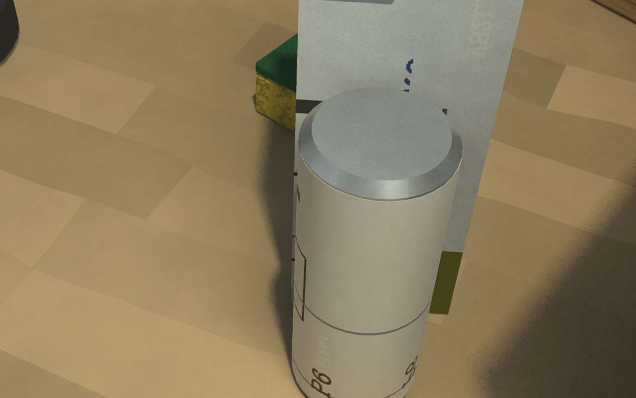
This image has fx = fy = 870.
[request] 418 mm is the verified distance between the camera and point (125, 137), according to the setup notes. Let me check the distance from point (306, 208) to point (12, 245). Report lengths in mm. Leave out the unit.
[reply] 170
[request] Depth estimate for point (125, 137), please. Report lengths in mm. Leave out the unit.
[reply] 418
